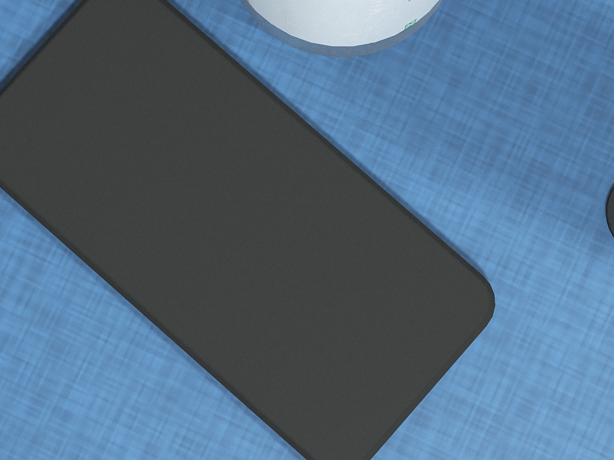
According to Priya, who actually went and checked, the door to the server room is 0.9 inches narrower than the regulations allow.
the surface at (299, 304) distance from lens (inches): 15.4
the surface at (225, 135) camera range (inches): 15.6
